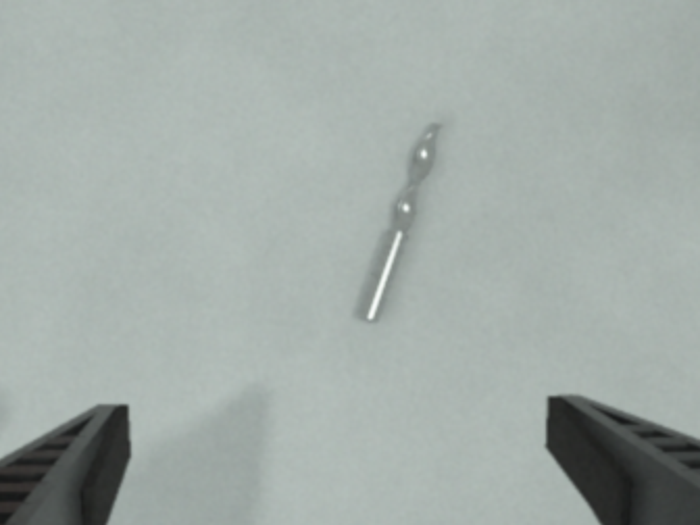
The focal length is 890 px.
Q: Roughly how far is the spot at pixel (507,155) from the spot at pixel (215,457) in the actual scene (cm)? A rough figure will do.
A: 13 centimetres.
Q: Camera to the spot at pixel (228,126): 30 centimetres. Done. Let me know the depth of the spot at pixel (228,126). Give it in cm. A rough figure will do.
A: 30 centimetres.
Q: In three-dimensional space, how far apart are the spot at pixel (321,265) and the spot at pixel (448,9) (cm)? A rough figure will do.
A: 10 centimetres.
